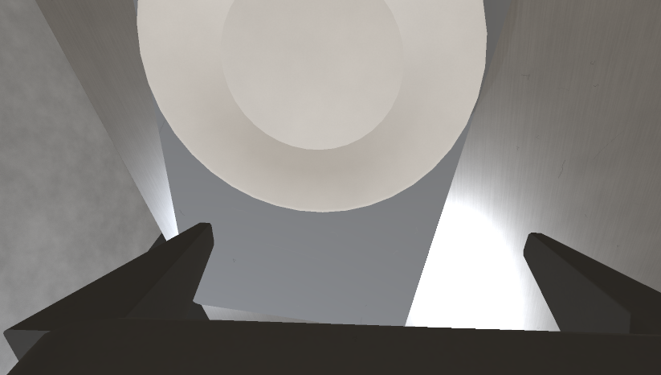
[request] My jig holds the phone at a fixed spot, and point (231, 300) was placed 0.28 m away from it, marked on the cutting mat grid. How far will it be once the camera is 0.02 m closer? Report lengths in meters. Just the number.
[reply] 0.26
